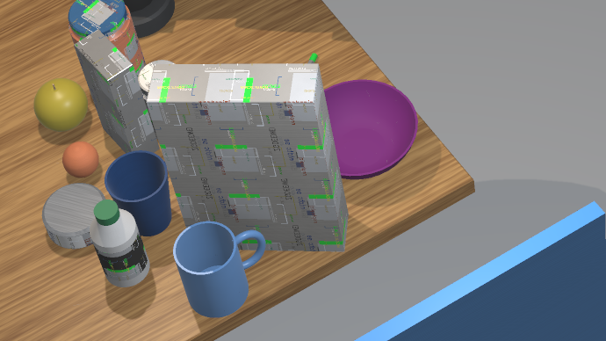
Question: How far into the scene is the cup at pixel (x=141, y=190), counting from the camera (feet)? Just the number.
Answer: 7.7

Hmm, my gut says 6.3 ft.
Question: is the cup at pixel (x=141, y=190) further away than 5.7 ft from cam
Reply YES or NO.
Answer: YES

